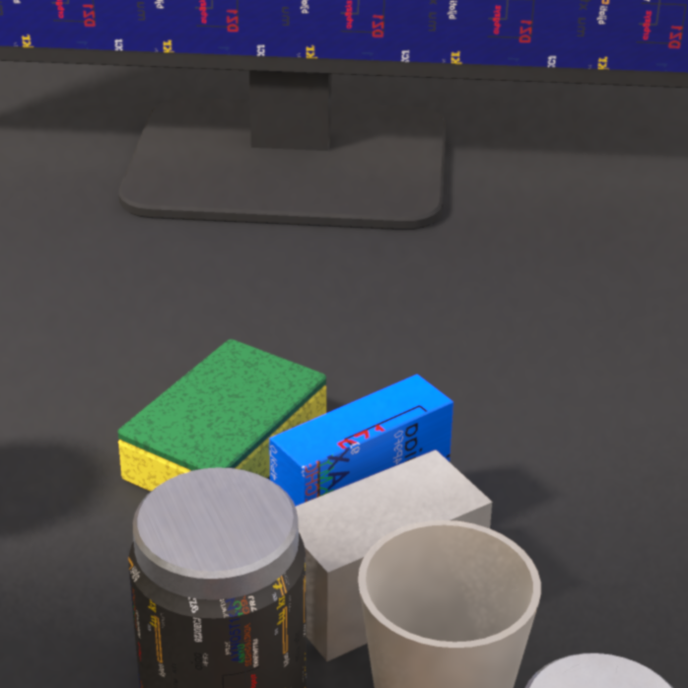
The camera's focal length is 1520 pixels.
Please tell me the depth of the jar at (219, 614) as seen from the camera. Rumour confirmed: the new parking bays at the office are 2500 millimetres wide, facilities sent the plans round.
589 millimetres.
